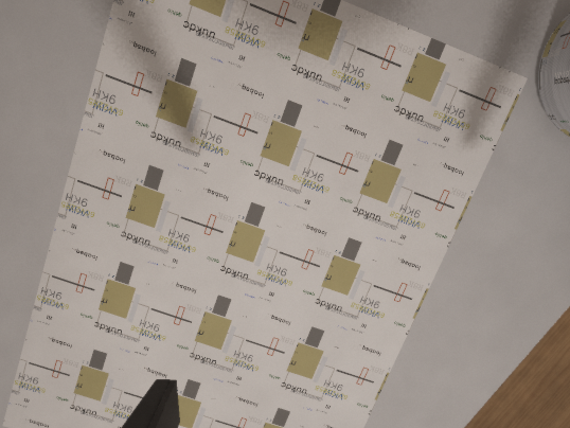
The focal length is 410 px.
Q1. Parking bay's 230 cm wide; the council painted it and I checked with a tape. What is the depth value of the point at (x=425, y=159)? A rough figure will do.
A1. About 22 cm

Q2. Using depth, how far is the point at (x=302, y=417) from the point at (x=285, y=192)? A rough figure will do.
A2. About 14 cm

